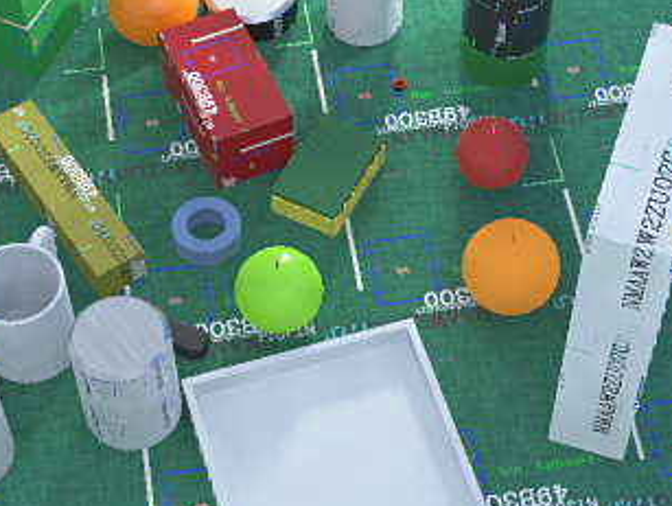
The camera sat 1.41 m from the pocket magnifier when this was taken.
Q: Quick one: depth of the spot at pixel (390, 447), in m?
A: 1.34 m
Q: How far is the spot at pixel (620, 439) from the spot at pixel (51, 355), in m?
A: 0.44 m
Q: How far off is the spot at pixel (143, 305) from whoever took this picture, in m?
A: 1.28 m
